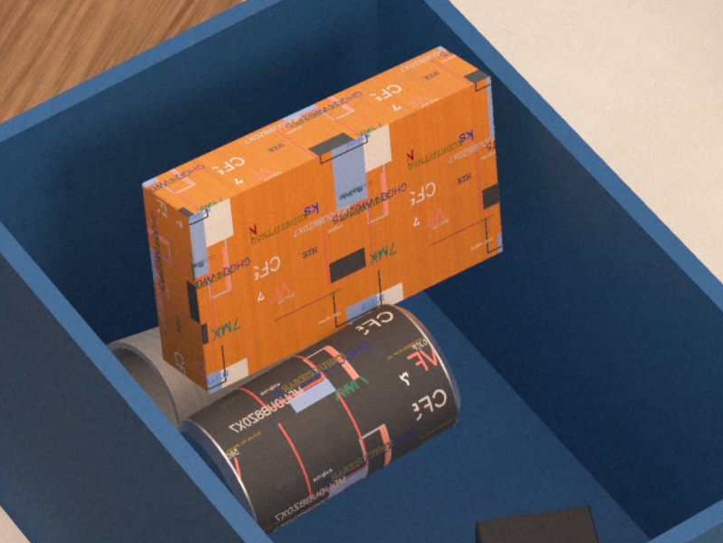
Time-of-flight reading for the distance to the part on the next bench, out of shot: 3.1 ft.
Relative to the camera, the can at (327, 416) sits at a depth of 7.4 ft.
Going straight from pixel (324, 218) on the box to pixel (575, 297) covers 0.5 ft.
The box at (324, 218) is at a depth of 7.4 ft.
